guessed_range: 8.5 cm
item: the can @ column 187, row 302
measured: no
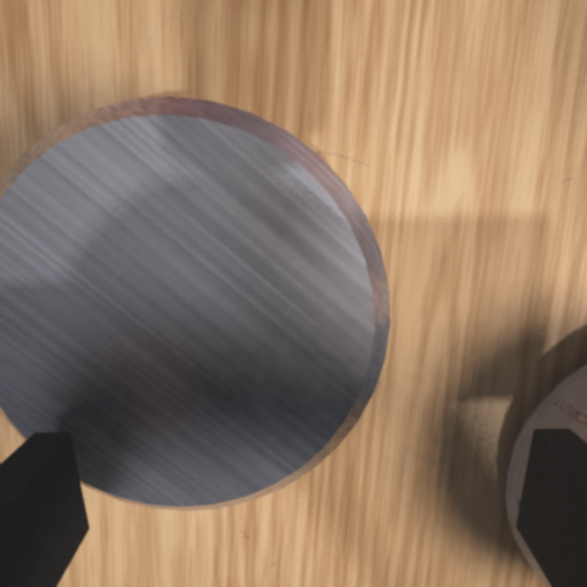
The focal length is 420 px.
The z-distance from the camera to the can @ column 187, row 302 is 8.1 cm.
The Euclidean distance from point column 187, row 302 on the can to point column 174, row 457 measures 3.2 cm.
